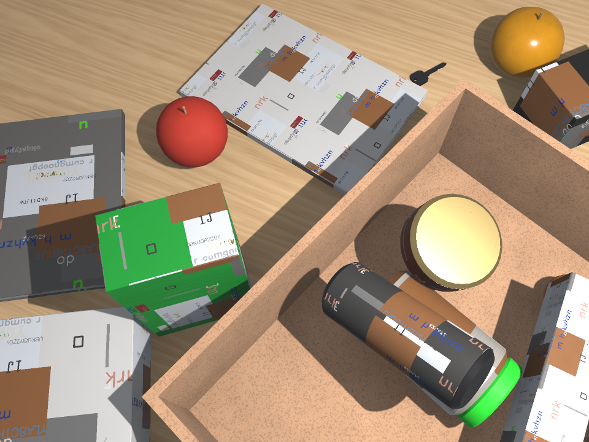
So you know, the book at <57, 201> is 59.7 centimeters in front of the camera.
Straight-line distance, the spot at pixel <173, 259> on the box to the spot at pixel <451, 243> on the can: 23.5 centimeters.
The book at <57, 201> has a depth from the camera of 59.7 centimeters.
